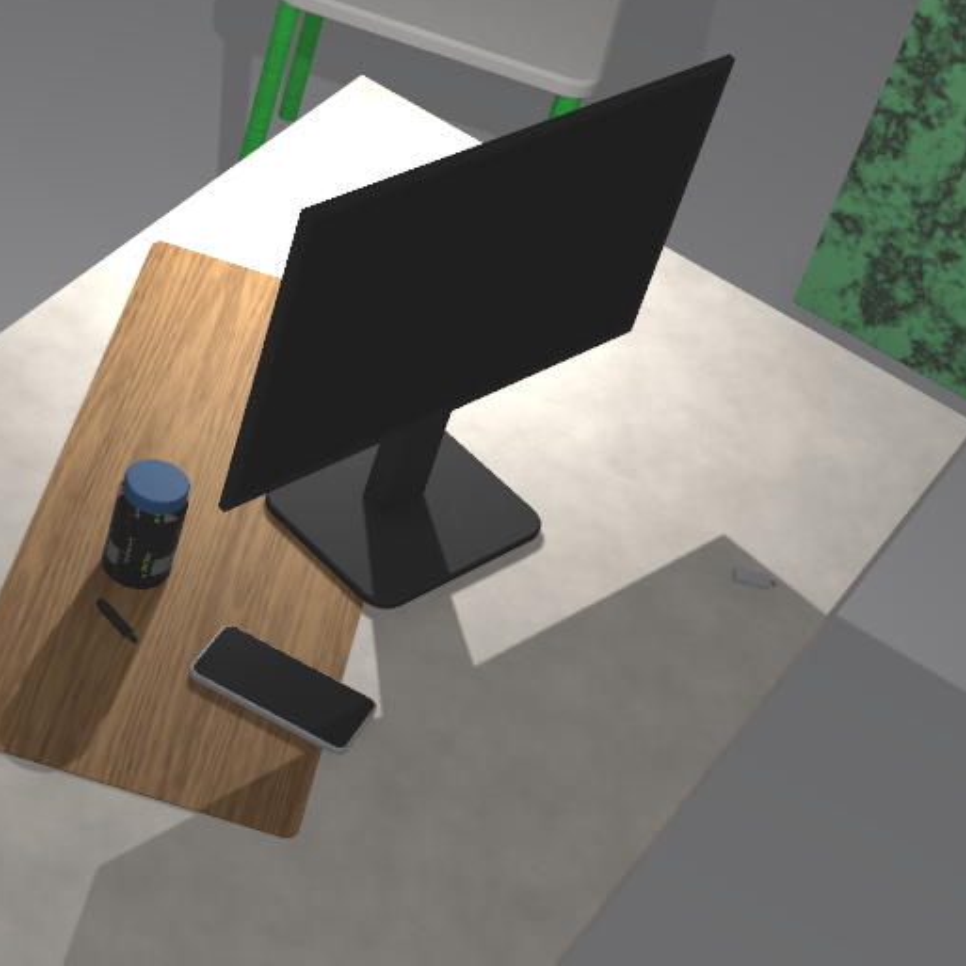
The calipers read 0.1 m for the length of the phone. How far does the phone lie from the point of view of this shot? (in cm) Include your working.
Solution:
Real span = 10.0 cm (from the question)
Edges: (205, 648), (360, 730)
Apparent span = sqrt((360 - 205)^2 + (730 - 648)^2) = 175 px
Focal length ≈ 2890 px
Distance from the camera = focal length * real span / apparent span = 2890 * 10.0 / 175 = 165.1 cm
